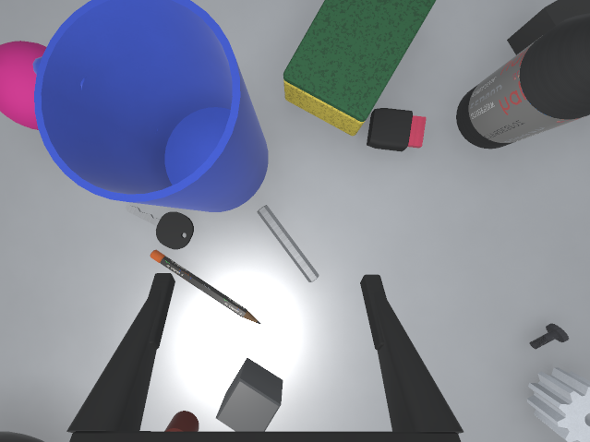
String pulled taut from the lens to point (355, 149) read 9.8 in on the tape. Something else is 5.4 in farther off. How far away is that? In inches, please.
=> 15.2 in
